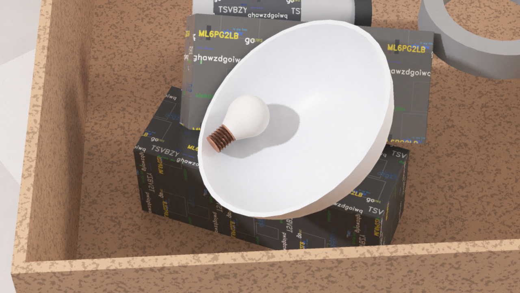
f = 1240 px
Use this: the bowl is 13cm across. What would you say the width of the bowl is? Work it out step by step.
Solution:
Physical size ≈ 13.0 cm (given)
So the width is 13.0 cm.
